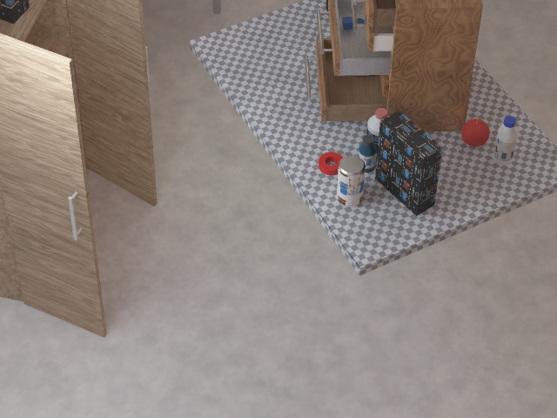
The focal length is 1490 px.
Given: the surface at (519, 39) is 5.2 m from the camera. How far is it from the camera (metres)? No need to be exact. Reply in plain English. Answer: You said it's 5.2 m.
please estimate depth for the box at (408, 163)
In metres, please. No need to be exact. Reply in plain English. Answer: That's 3.6 m.
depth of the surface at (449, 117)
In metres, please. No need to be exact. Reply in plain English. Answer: The camera is 3.9 m from the surface at (449, 117).
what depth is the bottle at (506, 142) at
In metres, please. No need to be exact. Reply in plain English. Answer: Depth: 3.8 m.
